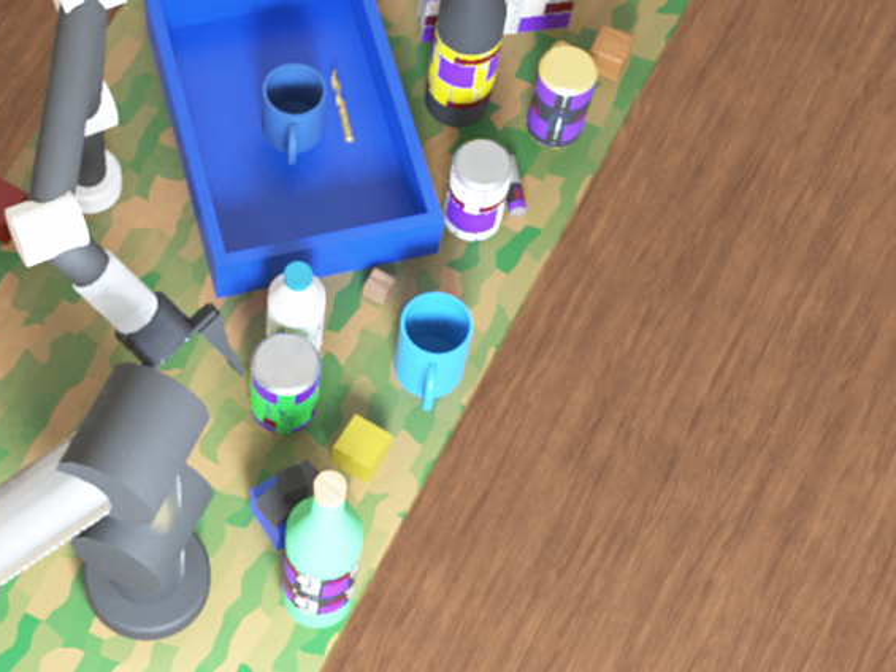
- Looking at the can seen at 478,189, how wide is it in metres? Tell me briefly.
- roughly 0.06 metres
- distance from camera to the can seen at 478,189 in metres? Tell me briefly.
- It's 2.41 metres away.
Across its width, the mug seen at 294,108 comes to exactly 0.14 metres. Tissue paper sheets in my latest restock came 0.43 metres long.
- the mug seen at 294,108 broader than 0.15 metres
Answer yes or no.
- No.
